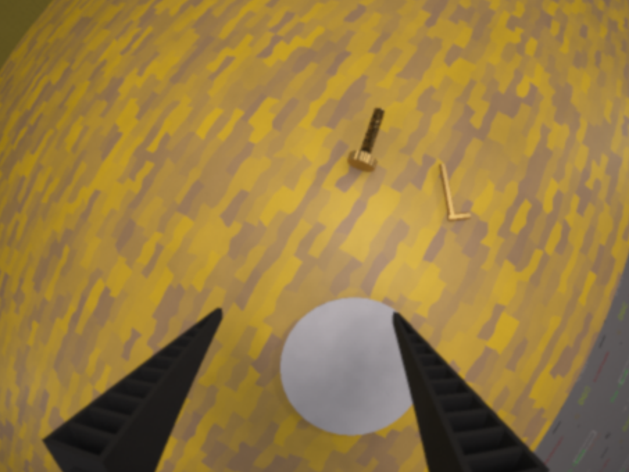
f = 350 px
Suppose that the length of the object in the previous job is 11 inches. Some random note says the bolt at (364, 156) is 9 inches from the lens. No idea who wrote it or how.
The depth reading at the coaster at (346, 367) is 8 inches.
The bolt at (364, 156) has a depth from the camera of 8 inches.
